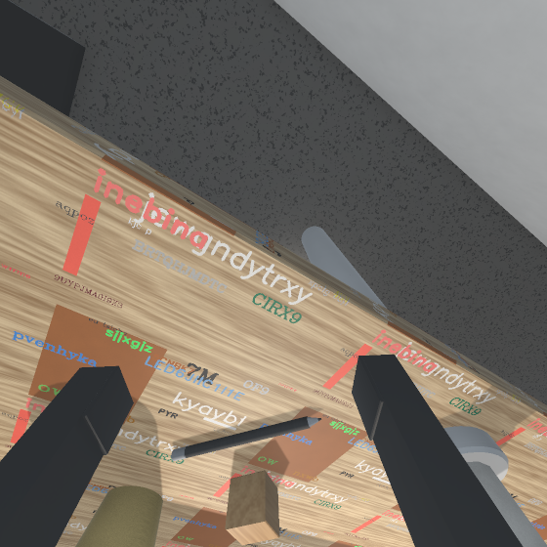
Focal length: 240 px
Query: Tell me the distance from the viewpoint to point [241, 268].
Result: The depth is 145 mm.
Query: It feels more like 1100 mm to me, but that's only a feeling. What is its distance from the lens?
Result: Depth: 145 mm.
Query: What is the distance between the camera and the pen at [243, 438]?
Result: Depth: 205 mm.
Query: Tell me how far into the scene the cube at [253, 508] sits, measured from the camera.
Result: About 216 mm from the camera.
